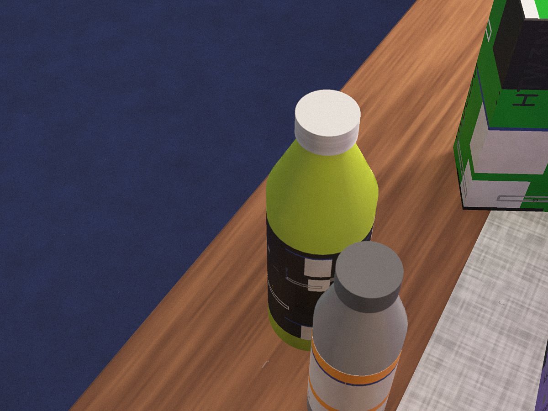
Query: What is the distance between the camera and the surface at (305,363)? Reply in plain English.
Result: Its depth is about 46.3 cm.
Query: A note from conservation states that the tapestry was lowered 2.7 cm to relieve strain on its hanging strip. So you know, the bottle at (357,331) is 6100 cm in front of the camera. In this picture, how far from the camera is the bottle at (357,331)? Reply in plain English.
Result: I think there's been a mix-up: it looks like 34.1 cm, not 6100 cm.
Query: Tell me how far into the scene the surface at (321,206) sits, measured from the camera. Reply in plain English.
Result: Roughly 36.1 cm from the viewpoint.
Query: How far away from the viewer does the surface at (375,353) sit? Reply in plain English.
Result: It's roughly 34.9 cm from the lens.
